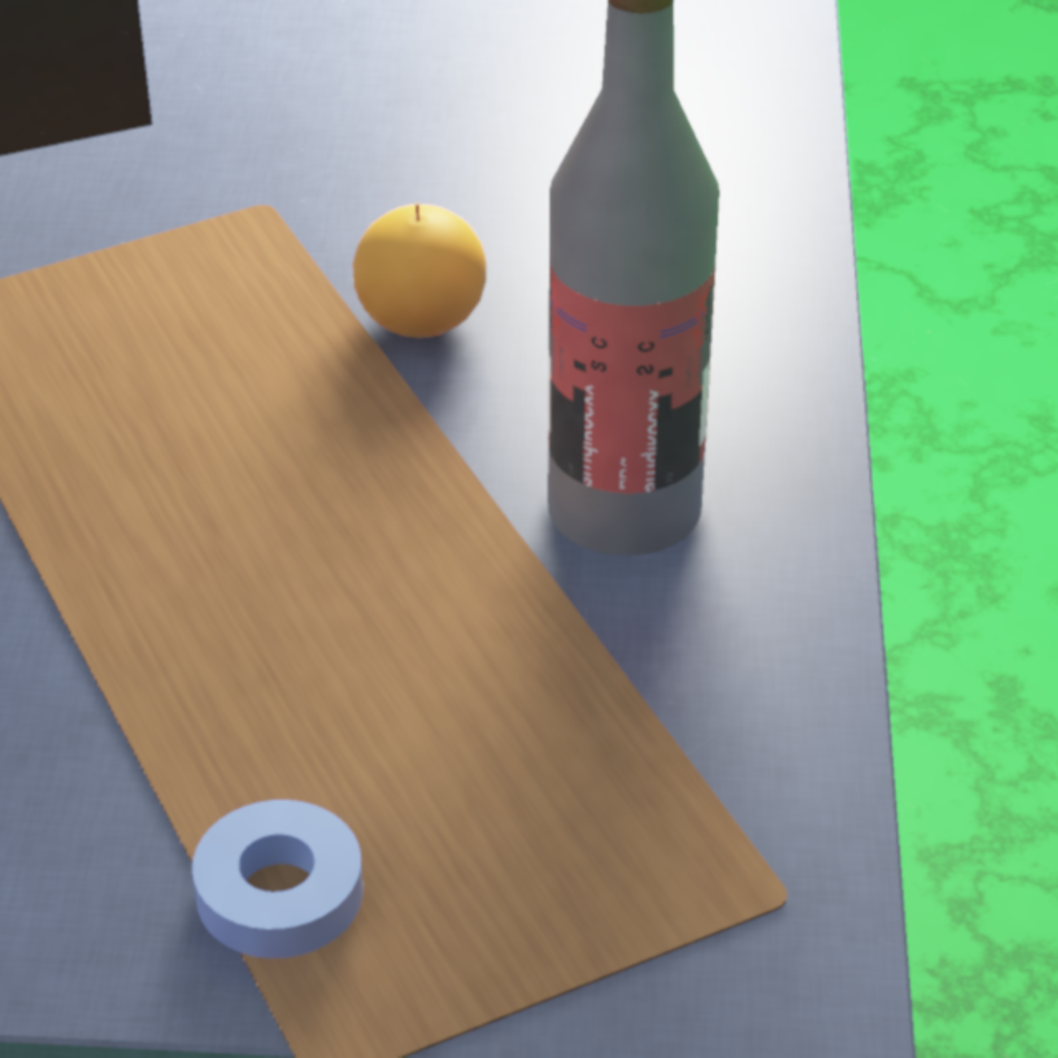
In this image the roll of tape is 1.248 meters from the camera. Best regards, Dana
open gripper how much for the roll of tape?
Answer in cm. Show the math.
Depth = 124.8 cm (given)
Edges: (196, 890), (360, 868)
Size in pixels = sqrt((360 - 196)^2 + (890 - 868)^2) = 165 px
Focal length: about 2600 px
Actual size = depth * size in pixels / focal length = 124.8 * 165 / 2600 = 7.9 cm
